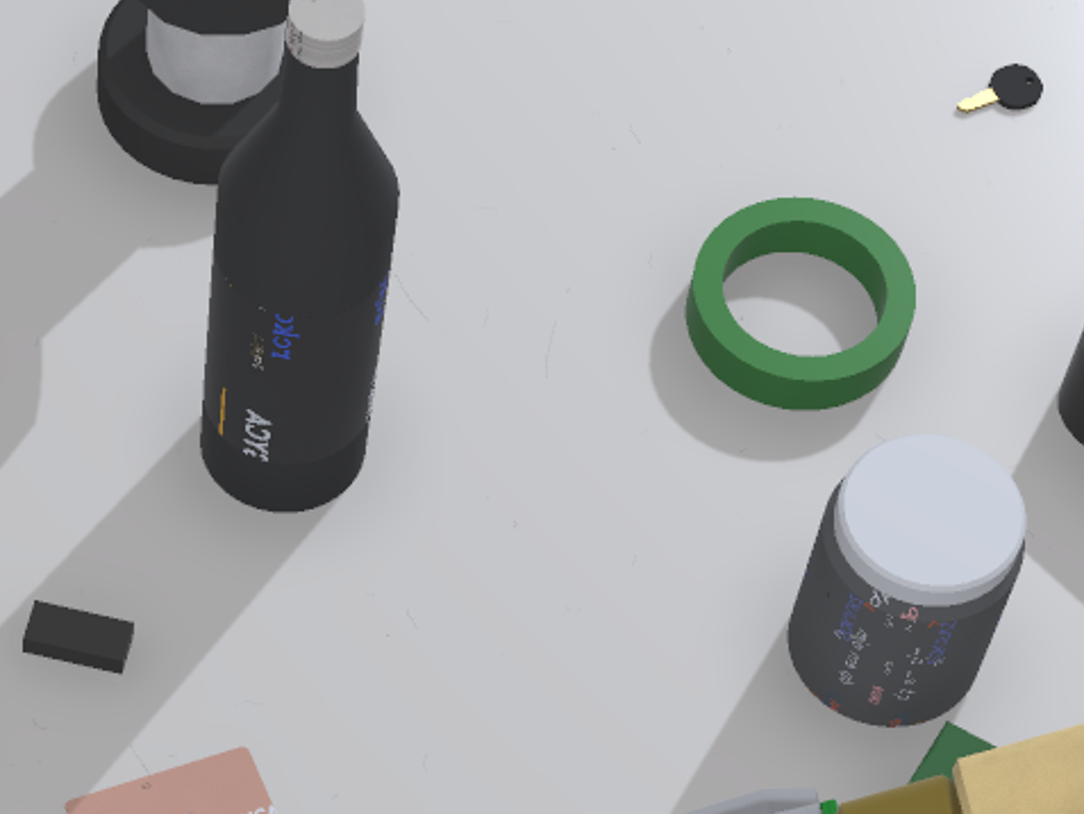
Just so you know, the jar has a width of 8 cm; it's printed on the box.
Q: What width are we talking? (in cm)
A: 8 cm.
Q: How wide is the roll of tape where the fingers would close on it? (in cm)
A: Roughly 10 cm.
